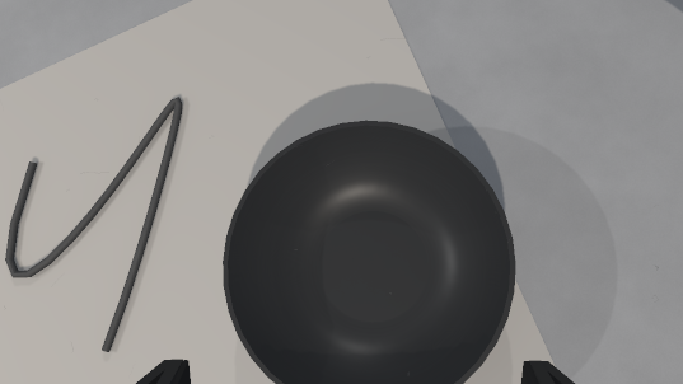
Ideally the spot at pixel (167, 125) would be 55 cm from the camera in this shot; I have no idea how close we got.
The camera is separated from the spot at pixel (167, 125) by 42 cm.
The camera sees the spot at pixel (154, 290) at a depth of 40 cm.
